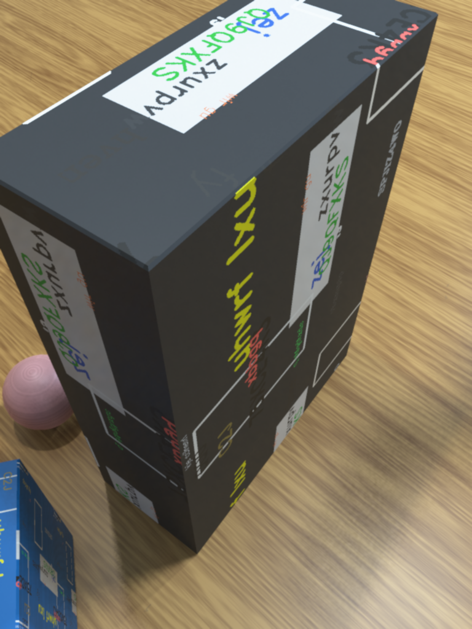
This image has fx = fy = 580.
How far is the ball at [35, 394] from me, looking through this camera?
12.3 inches
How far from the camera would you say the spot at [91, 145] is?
6.2 inches
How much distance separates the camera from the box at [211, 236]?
5.7 inches
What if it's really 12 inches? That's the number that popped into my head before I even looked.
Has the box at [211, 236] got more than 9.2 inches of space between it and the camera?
no
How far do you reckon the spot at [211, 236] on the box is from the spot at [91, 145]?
1.7 inches
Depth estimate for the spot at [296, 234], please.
7.7 inches
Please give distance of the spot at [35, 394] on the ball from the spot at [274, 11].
8.7 inches
